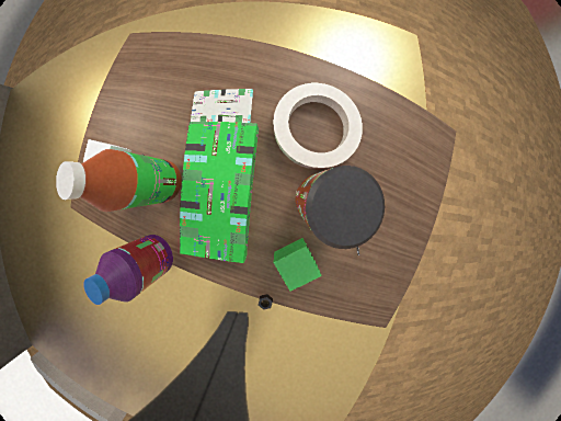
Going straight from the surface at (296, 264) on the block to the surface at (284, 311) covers 10.4 centimeters.
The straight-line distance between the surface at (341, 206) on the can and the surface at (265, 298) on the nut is 19 centimeters.
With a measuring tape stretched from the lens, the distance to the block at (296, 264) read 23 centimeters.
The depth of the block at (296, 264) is 23 centimeters.
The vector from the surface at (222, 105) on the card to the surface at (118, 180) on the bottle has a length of 16.4 centimeters.
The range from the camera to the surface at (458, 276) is 99.4 centimeters.
